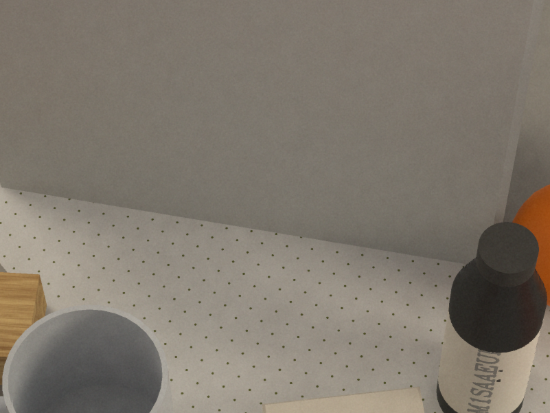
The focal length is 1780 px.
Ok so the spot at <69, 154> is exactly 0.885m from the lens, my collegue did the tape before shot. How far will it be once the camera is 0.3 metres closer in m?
Going by the figure you gave, it's 0.585 metres.
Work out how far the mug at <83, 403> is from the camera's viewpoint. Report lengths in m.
The mug at <83, 403> has a depth from the camera of 0.852 metres.
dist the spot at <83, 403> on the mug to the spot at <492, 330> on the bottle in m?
The spot at <83, 403> on the mug and the spot at <492, 330> on the bottle are 0.209 metres apart.
